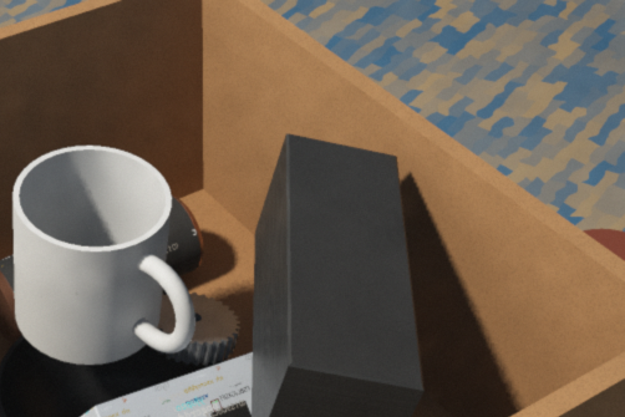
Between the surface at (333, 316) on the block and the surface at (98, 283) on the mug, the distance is 134 mm.
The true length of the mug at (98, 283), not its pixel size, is 116 mm.
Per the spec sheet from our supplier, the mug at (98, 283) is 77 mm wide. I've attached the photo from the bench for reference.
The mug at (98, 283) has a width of 77 mm.
